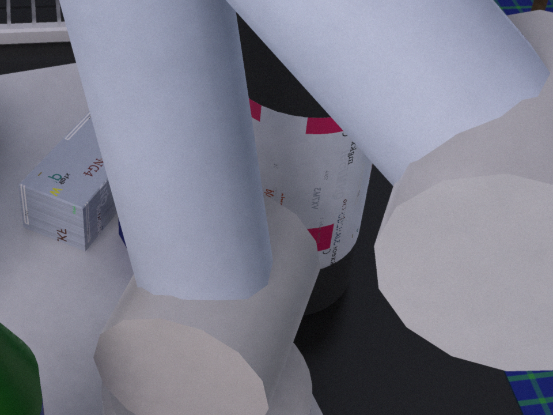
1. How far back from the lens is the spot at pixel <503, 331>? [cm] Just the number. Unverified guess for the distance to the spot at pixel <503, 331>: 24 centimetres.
33.2
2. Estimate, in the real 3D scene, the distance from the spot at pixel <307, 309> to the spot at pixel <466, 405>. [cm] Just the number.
11
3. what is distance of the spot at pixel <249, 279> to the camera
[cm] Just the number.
45.8
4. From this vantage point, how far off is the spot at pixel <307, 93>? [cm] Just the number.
50.5
